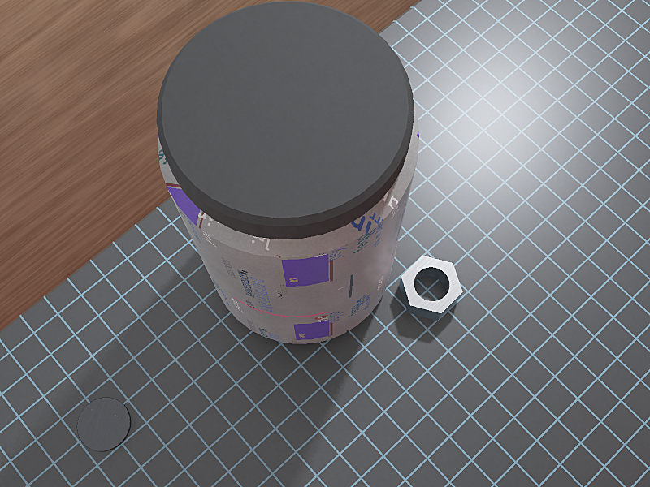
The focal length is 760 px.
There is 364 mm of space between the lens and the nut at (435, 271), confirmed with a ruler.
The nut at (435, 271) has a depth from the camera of 364 mm.
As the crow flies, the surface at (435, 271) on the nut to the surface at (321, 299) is 93 mm.
